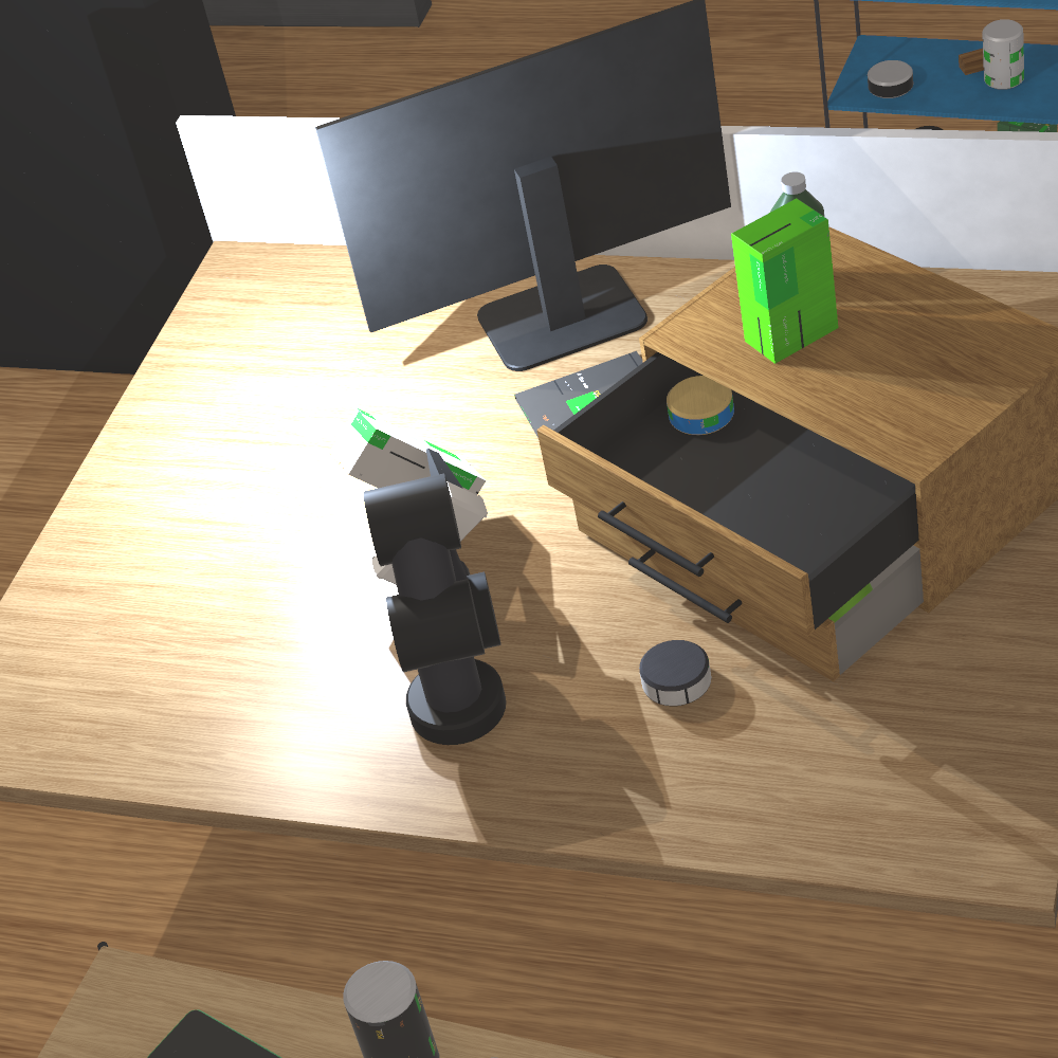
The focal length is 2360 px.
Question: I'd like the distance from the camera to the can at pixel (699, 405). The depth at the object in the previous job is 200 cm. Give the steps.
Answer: Physical size ~ 8.4 cm
Endpoints: (667, 405), (732, 405)
Size in the image = 732 - 667 = 65 px
Depth = focal length * physical size / size in the image = 2360 * 8.4 / 65 = 305.0 cm
